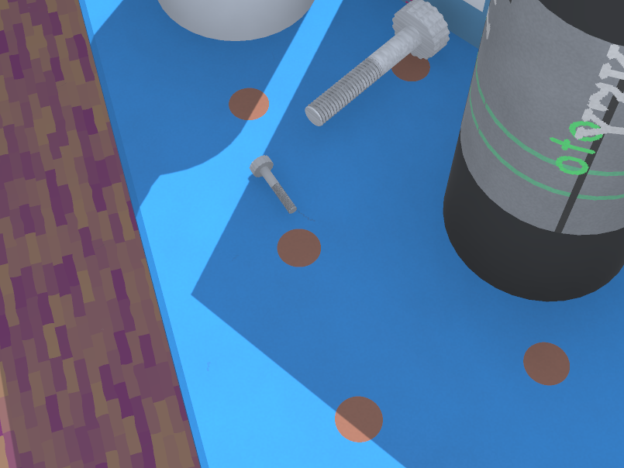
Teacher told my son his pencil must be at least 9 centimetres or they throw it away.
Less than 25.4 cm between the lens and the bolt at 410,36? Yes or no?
no
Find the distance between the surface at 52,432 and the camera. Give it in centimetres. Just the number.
108.4
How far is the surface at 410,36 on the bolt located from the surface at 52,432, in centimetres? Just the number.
83.9
